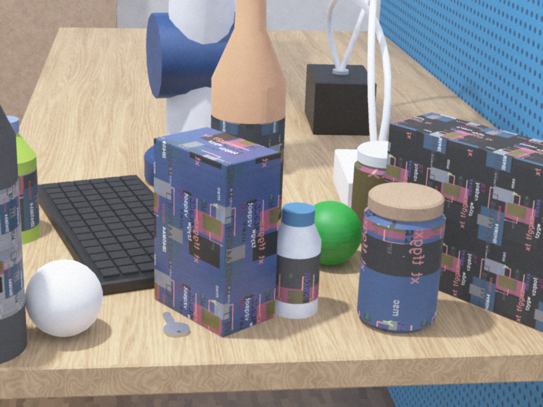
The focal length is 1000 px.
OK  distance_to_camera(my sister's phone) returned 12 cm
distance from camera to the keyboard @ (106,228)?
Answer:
roughly 107 cm
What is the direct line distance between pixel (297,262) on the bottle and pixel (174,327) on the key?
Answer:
roughly 12 cm
